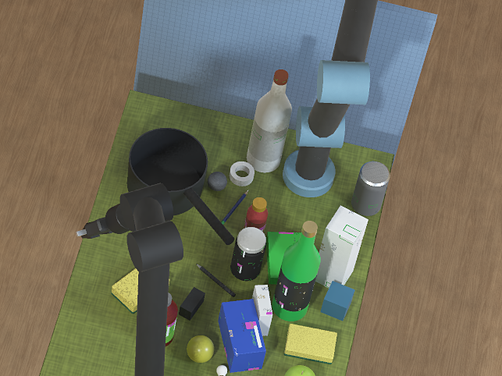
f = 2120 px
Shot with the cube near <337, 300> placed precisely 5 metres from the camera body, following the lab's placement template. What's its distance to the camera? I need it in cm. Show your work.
Depth = 500.0 cm (given)
So the depth is 500.0 cm.
